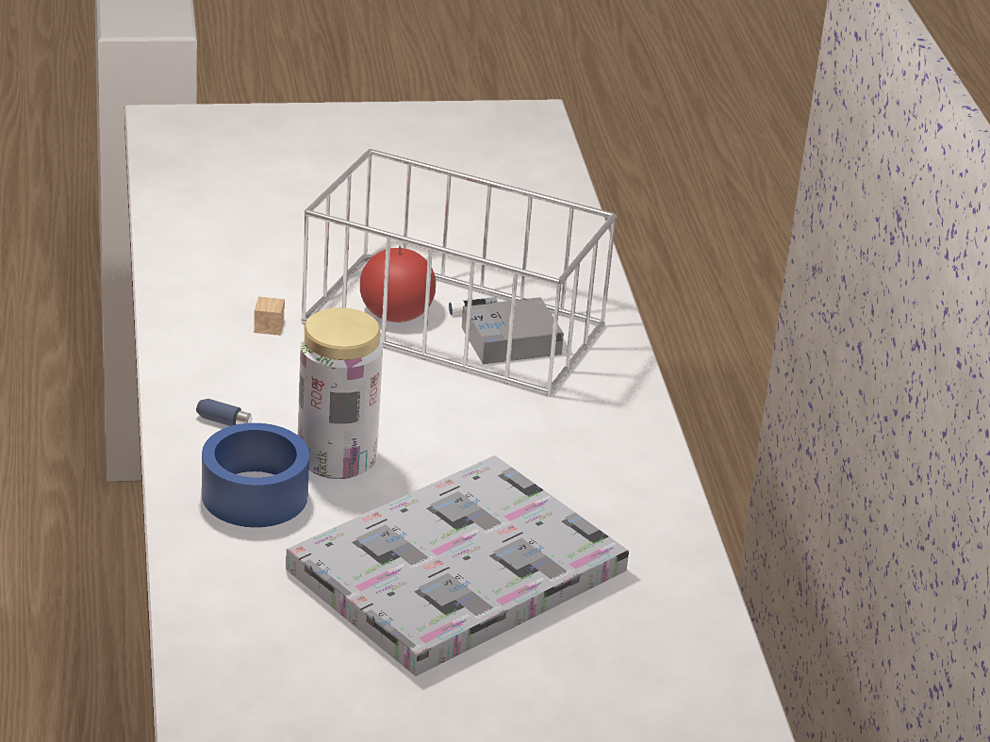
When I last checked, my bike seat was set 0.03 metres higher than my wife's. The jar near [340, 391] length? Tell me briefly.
Along its longest axis, the jar near [340, 391] measures 0.16 metres.
